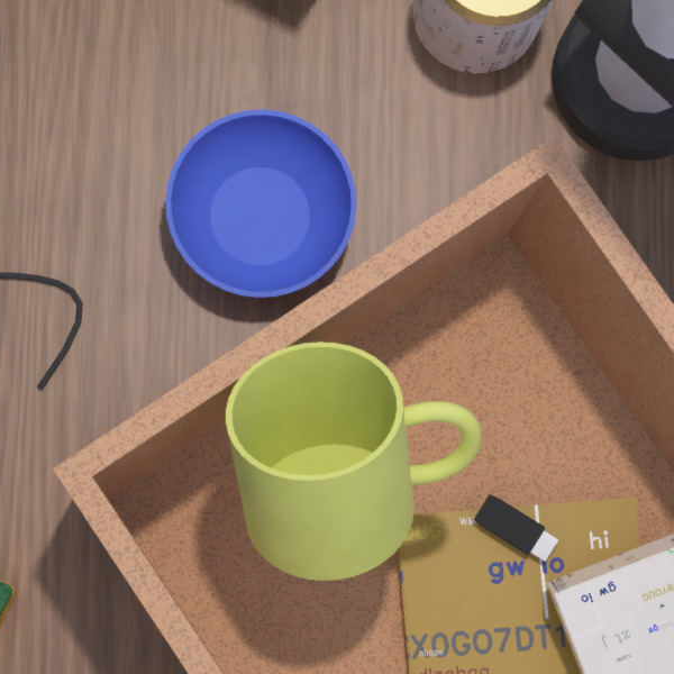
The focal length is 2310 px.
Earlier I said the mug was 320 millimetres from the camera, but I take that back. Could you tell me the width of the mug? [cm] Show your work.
Depth ≈ 114.2 cm
Endpoints: (240, 378), (411, 522)
Size in the image = √((411 − 240)² + (522 − 378)²) = 224 px
Physical size = depth × size in the image / focal length = 114.2 × 224 / 2310 = 11.1 cm
